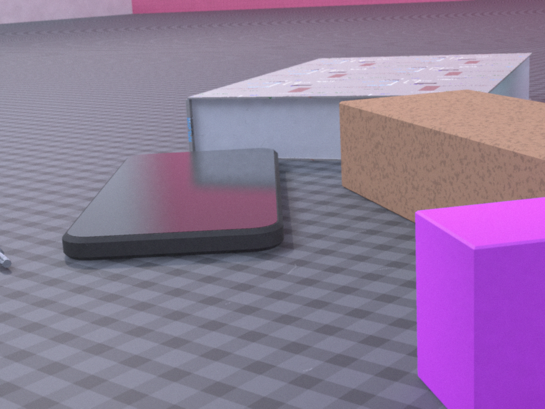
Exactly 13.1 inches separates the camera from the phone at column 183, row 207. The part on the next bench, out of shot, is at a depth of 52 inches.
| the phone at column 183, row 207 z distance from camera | 13.1 inches |
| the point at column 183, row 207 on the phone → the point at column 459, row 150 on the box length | 4.2 inches |
